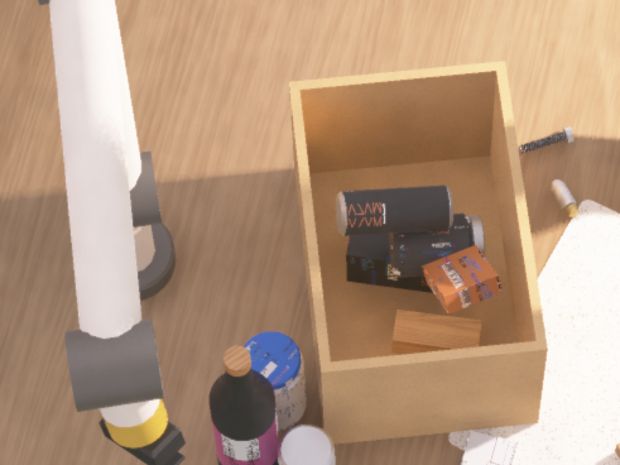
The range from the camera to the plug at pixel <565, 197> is 348 cm.
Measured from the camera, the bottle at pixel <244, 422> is 316 cm away.
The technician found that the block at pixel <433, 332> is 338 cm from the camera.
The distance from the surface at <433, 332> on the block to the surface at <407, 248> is 13 cm.
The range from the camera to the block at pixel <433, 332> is 338 cm.
